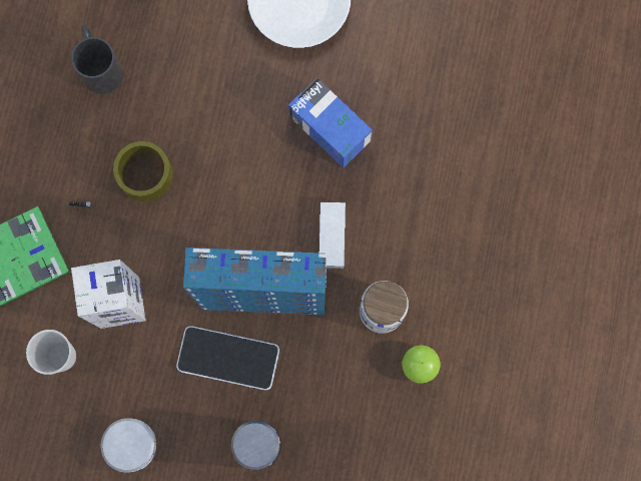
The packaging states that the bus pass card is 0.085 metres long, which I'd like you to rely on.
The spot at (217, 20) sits 2.1 metres from the camera.
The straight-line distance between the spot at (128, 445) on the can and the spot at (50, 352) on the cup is 0.21 metres.
